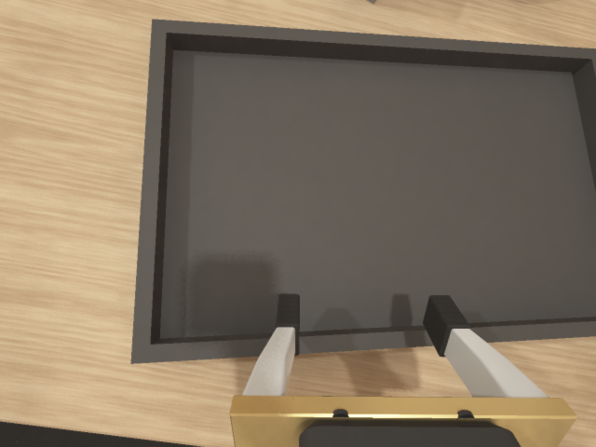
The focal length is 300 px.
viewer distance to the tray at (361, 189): 172 mm
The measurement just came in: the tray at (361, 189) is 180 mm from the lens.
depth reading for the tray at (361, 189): 180 mm
